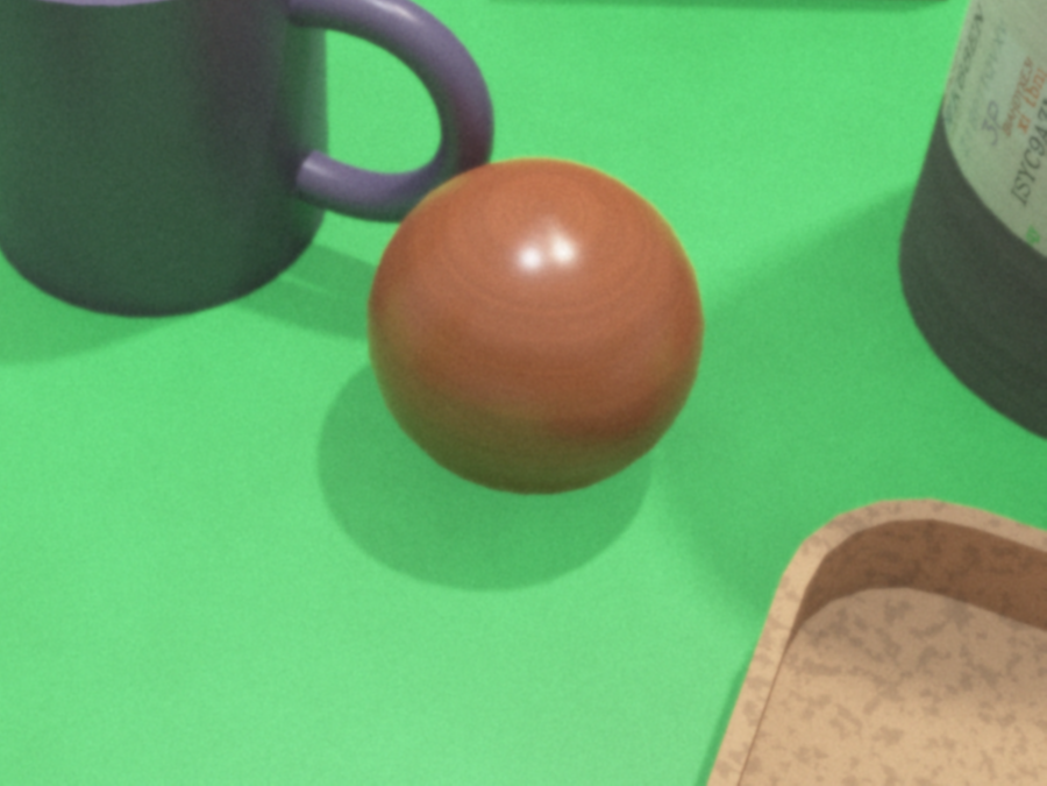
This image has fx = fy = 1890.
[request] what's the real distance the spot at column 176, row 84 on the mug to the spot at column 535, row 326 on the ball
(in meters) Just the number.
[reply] 0.07
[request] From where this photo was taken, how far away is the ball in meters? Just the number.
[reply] 0.29
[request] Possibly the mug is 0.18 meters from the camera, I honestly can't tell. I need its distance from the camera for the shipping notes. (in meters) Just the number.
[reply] 0.32
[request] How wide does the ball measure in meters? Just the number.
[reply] 0.05
